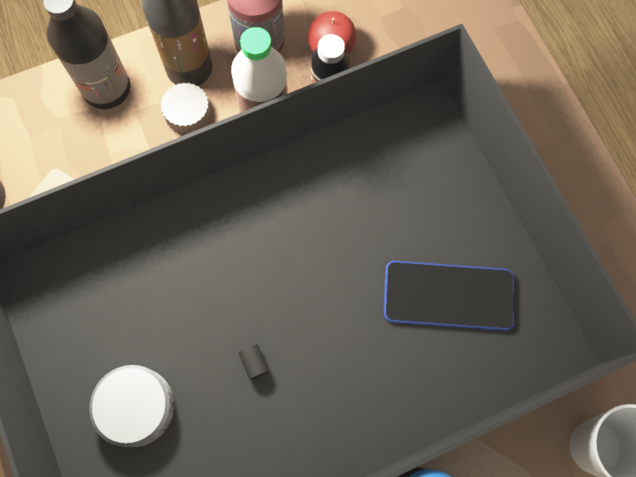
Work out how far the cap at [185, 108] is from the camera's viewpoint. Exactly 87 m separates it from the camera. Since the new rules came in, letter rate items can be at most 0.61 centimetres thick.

That 87 m doesn't fit this picture. I'd estimate 87 centimetres.

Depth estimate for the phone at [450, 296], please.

82.6 centimetres

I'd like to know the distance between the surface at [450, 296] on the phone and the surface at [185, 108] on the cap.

38.6 centimetres

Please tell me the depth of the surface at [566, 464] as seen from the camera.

78.7 centimetres

